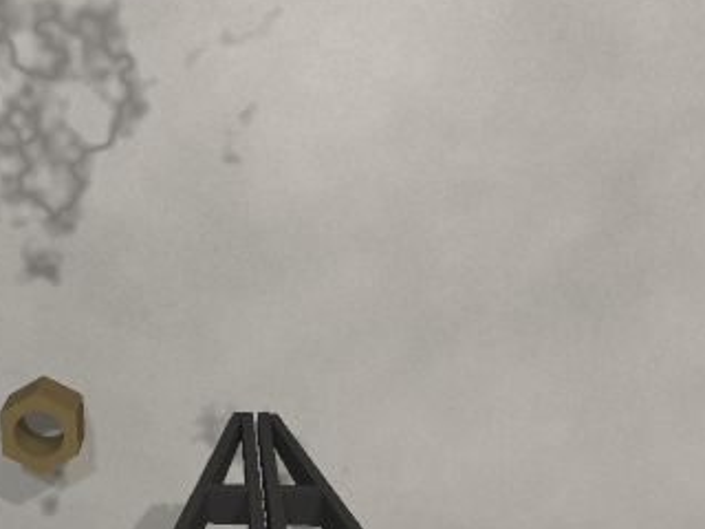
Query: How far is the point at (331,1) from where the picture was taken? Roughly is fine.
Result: about 7 in
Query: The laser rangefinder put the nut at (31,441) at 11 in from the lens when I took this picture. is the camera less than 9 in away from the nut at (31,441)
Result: no
